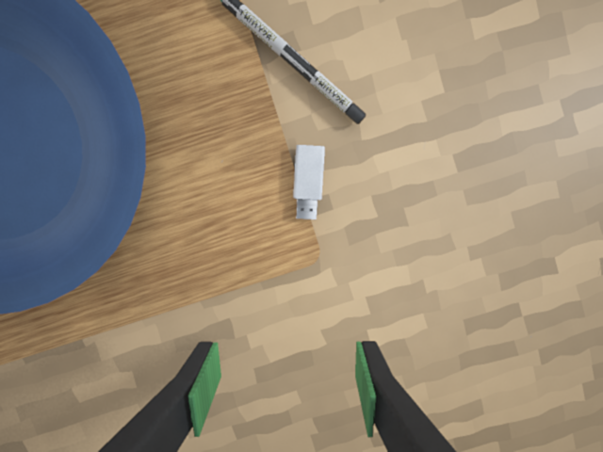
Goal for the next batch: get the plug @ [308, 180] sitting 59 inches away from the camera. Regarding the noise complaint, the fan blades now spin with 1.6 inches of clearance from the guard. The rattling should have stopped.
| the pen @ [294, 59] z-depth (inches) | 6.5 |
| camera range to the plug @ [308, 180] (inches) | 6.8 |
